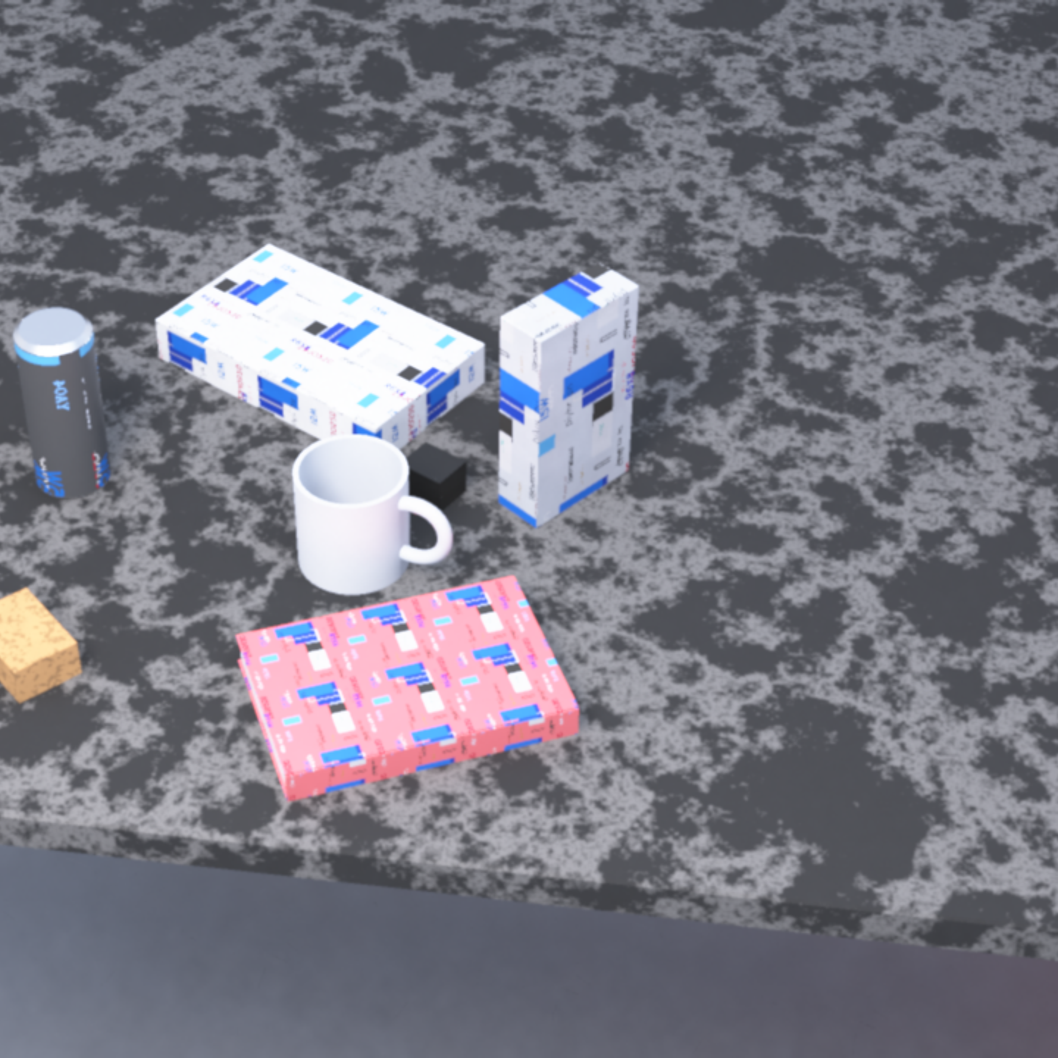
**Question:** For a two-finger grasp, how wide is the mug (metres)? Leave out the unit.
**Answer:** 0.09

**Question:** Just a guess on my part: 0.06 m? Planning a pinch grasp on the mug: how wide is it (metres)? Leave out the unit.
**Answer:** 0.09

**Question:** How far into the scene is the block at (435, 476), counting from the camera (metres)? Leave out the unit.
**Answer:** 1.65

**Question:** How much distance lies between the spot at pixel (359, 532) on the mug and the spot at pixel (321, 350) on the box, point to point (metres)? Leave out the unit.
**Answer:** 0.23

